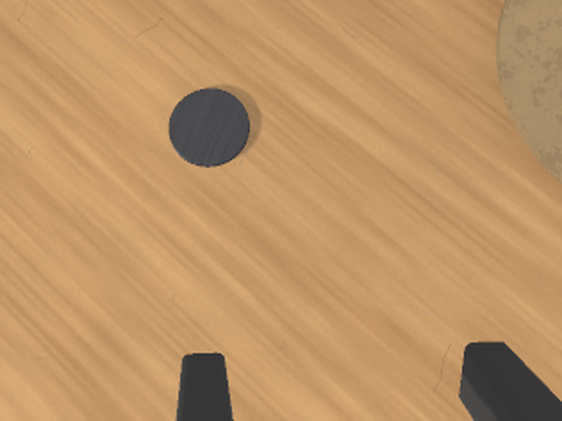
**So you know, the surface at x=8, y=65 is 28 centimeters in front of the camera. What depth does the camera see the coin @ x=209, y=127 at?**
around 27.1 centimeters

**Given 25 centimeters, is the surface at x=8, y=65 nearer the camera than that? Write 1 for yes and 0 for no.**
0

